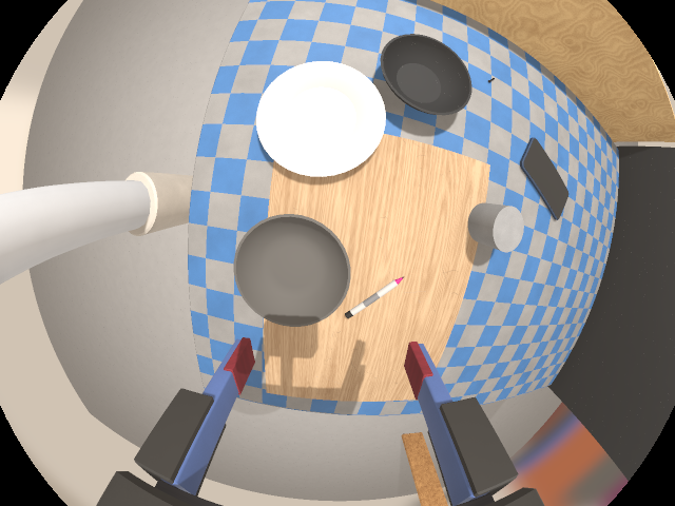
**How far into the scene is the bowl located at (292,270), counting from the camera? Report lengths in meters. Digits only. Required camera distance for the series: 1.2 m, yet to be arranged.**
0.271

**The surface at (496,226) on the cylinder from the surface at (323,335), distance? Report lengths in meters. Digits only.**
0.259

